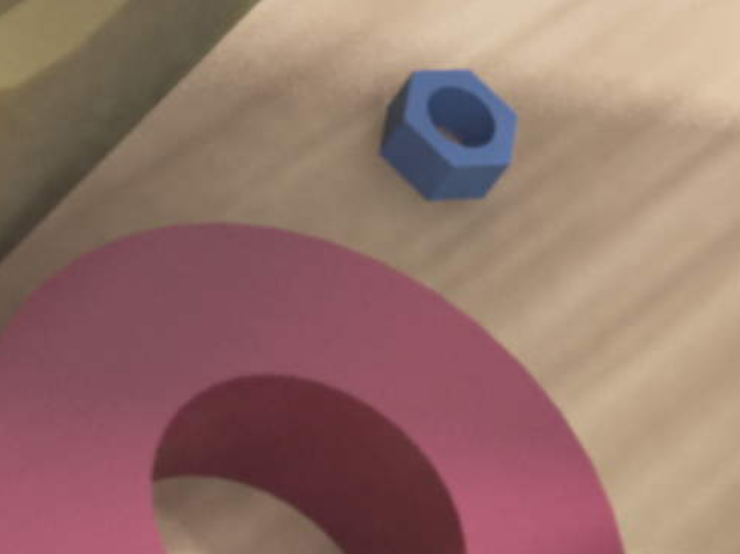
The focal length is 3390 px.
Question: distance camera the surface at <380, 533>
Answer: 33.2 centimeters

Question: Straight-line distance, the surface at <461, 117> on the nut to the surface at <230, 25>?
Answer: 2.8 centimeters

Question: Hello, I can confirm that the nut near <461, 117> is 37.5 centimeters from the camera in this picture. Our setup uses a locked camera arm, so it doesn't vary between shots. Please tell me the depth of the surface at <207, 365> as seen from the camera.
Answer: 31.8 centimeters

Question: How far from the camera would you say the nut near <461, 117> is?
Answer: 37.5 centimeters

